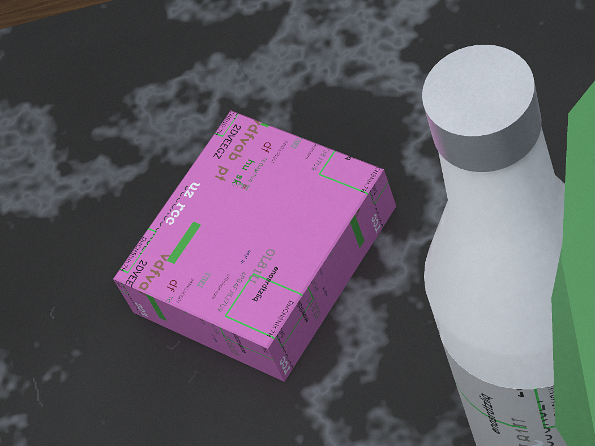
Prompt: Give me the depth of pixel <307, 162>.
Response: ~73.2 cm.

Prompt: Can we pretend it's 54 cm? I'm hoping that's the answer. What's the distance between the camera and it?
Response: ~73.2 cm.

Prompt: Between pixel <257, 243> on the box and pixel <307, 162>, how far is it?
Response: ~4.1 cm.

